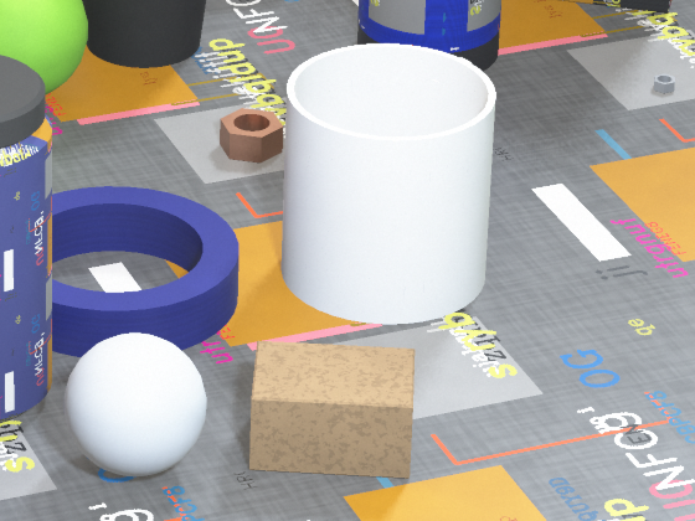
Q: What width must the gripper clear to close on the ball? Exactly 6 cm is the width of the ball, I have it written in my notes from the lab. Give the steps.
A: True size ≈ 6.0 cm (given)
Answer: 6.0 cm
